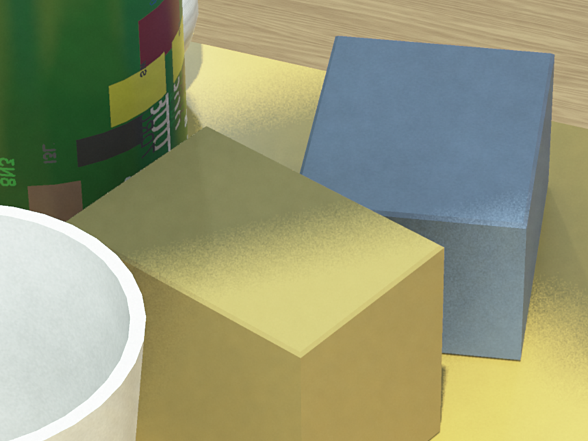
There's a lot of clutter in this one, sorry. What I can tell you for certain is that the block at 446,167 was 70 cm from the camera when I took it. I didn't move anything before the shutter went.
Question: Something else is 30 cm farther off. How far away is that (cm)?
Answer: 100

